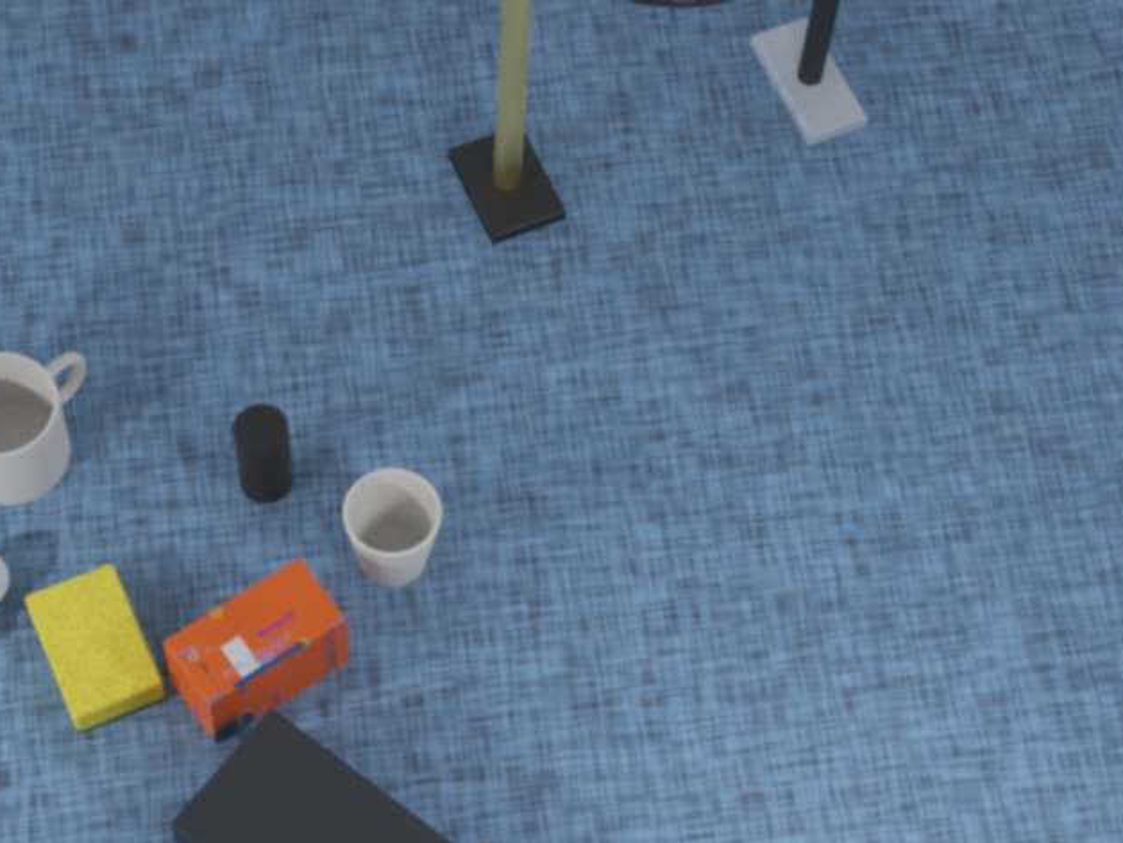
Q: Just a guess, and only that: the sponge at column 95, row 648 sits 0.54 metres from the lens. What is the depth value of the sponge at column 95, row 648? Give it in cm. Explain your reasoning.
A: True size: about 11.1 cm
Endpoints: (69, 581), (123, 717)
Size in pixels = sqrt((123 - 69)^2 + (717 - 581)^2) = 146 px
Focal length: about 2610 px
Distance = focal length * true size / size in pixels = 2610 * 11.1 / 146 = 198.4 cm
